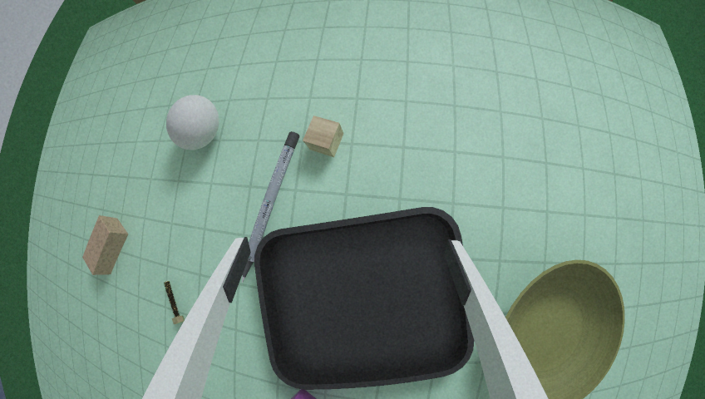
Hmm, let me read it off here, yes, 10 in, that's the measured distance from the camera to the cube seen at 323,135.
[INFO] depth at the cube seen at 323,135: 10 in.
